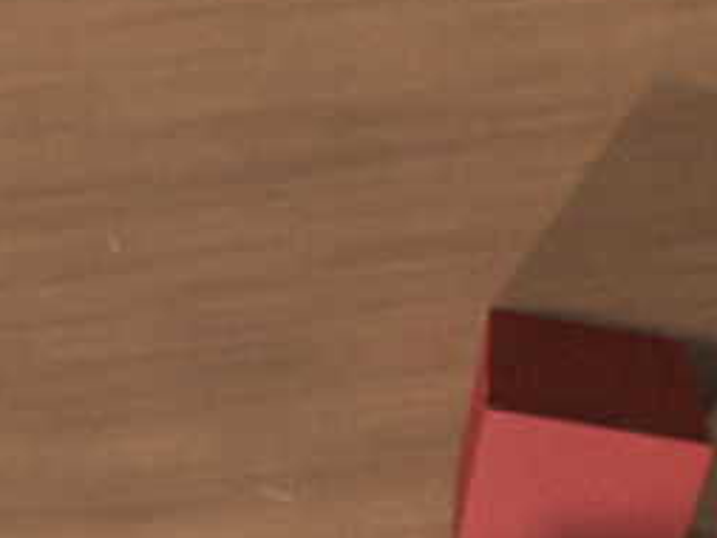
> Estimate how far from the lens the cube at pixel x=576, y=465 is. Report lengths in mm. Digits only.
180
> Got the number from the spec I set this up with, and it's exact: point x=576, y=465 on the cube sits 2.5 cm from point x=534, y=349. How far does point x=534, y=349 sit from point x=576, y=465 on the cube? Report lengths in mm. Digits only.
25
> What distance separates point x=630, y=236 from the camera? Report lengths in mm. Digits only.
198
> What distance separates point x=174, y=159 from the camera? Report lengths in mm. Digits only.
203
